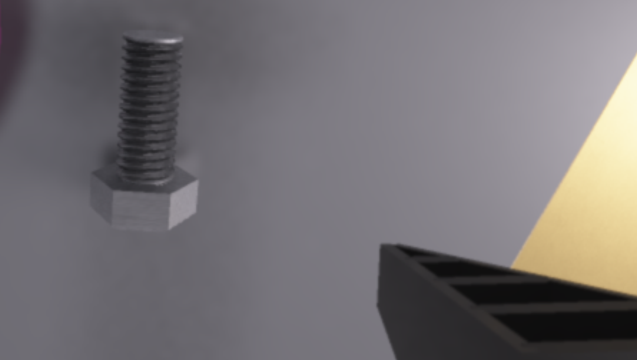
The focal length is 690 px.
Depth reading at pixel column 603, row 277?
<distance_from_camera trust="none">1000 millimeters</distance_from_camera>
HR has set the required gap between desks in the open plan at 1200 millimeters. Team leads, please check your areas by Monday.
About 1144 millimeters.
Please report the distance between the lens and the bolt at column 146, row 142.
About 211 millimeters.
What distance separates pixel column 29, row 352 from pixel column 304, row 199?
About 120 millimeters.
